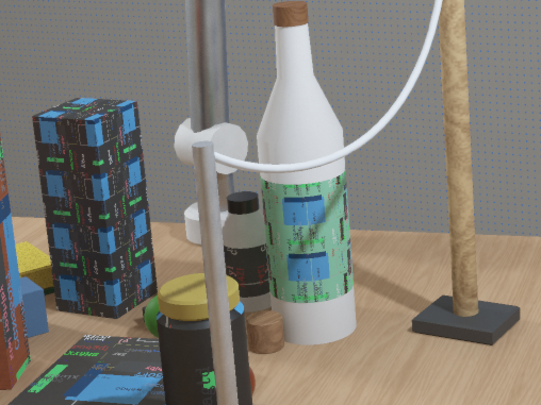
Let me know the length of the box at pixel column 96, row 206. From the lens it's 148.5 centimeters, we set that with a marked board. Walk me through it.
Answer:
Depth ~ 148.5 cm (as stated)
Edge pixels: (83, 98), (107, 317)
Size in pixels = sqrt((107 - 83)**2 + (317 - 98)**2) = 220 px
Focal length ~ 1390 px
Physical size = depth * size in pixels / focal length = 148.5 * 220 / 1390 = 23.5 cm
